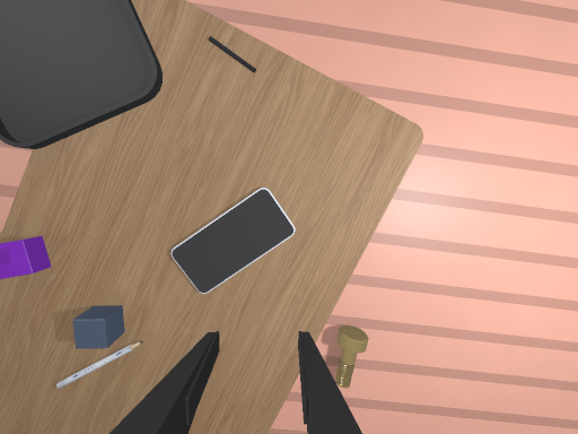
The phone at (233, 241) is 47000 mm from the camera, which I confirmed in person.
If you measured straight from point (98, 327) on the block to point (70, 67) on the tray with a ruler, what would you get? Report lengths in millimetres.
about 305 mm
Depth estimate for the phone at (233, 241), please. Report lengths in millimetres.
That 47000 mm doesn't fit this picture. I'd estimate 331 mm.
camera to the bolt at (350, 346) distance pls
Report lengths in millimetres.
about 323 mm
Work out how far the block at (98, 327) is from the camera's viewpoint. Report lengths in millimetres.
about 310 mm
